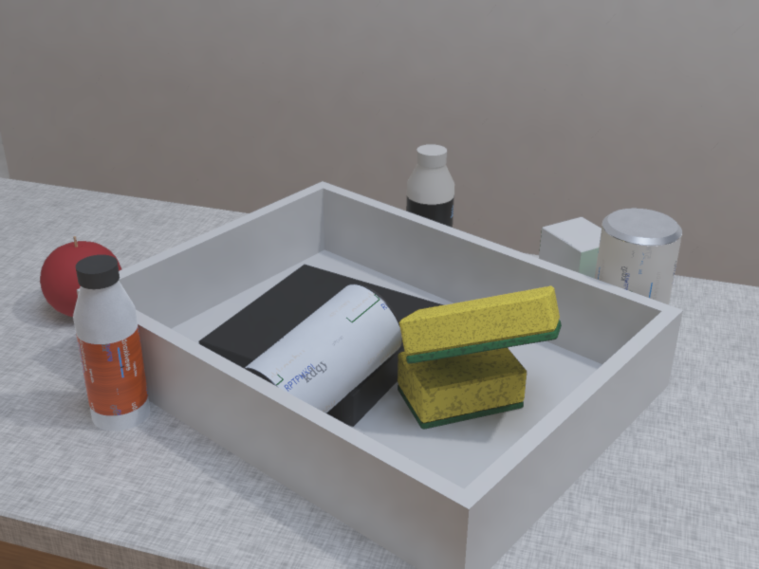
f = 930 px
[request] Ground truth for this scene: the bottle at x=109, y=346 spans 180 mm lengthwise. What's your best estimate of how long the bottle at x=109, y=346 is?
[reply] 180 mm
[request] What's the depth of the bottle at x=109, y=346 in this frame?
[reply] 871 mm
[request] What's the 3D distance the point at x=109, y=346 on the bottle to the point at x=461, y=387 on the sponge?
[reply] 339 mm
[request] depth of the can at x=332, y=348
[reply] 875 mm
